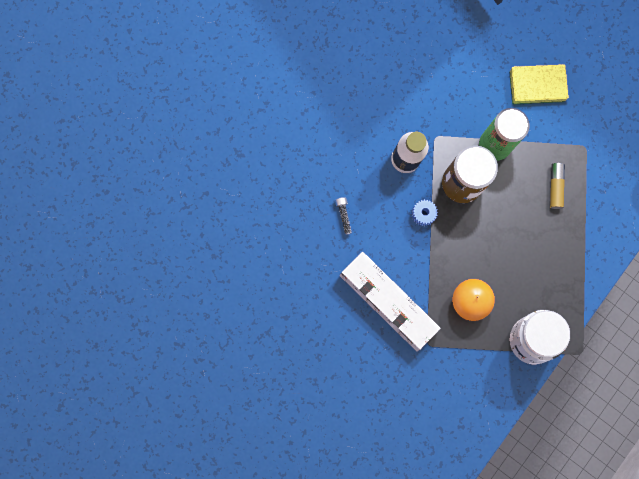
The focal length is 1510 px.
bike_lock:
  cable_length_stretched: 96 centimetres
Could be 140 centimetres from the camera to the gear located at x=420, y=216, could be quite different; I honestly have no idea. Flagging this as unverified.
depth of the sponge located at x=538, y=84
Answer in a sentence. The depth is 240 centimetres.
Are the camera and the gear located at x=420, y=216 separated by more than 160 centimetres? Yes
